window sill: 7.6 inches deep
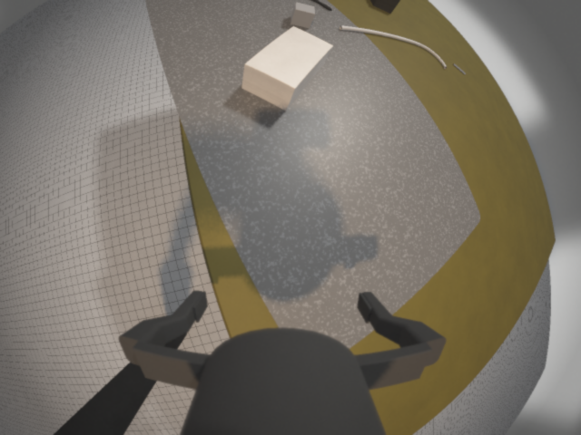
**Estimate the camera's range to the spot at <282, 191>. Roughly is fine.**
7 inches.

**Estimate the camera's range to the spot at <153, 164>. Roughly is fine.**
40 inches.

